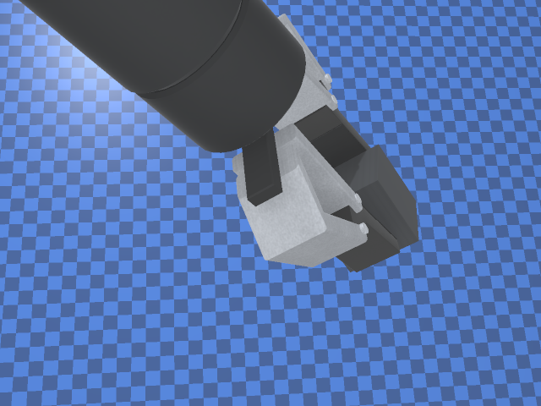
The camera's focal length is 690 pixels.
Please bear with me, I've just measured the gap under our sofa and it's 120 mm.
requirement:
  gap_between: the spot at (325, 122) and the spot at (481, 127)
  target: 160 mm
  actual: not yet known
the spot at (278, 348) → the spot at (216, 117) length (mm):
297
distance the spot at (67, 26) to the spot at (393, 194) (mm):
164
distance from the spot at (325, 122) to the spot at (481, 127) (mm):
298
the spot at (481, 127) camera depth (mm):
576
